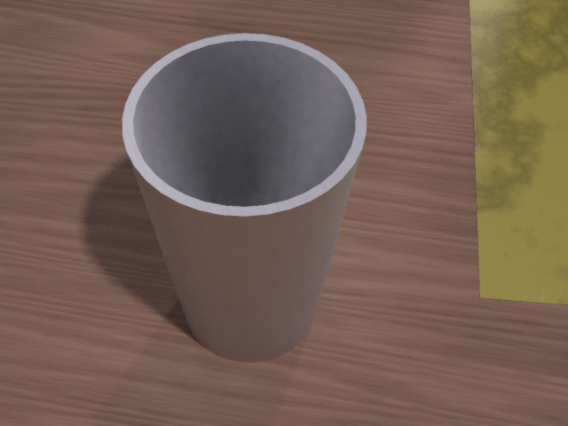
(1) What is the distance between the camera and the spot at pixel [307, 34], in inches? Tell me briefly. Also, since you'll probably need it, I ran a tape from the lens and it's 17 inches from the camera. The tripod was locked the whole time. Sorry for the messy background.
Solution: From what you told me, 17 inches.
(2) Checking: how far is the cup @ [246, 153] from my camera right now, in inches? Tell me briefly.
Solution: 13 inches from the camera.
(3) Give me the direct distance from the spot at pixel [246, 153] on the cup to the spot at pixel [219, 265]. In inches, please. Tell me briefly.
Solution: Straight line: 2 inches.
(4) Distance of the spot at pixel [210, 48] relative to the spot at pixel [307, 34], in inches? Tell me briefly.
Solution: 6 inches
